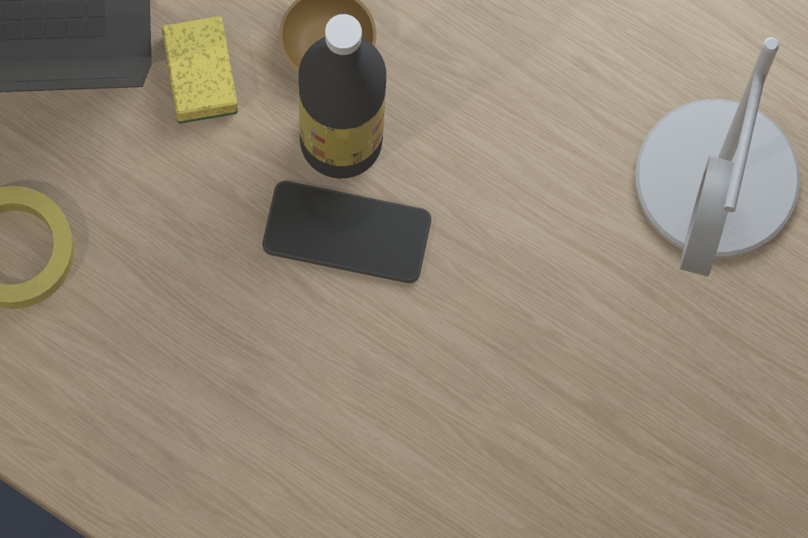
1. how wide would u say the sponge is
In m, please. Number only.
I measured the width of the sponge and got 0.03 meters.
0.03
